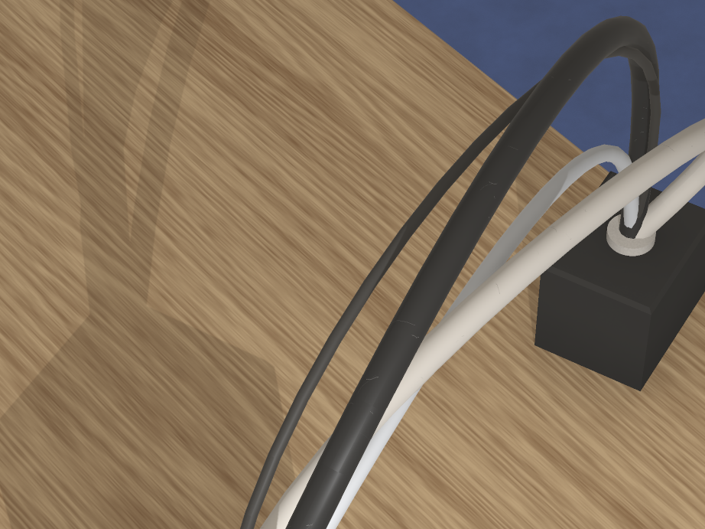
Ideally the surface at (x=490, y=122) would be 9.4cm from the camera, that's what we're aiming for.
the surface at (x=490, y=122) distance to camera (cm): 121.8
